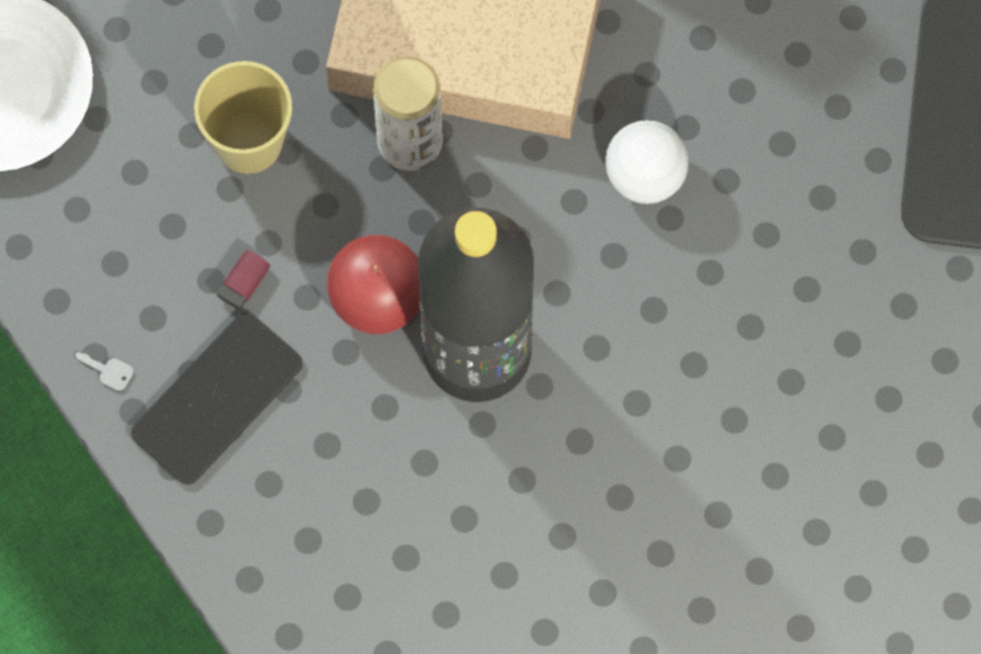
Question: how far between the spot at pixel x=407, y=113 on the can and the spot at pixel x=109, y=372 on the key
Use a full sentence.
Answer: The direct distance between the spot at pixel x=407, y=113 on the can and the spot at pixel x=109, y=372 on the key works out to 0.32 metres.

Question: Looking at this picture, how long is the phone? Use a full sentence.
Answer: The true length of the phone, not its pixel size, is 0.14 metres.

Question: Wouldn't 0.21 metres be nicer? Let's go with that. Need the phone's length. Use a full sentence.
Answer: The true length of the phone, not its pixel size, is 0.14 metres.

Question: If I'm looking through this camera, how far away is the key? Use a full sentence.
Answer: The key has a depth from the camera of 3.7 metres.

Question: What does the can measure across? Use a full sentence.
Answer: The width of the can is 0.05 metres.

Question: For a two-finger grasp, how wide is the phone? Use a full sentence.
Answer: Edge to edge, the phone spans 0.07 metres.

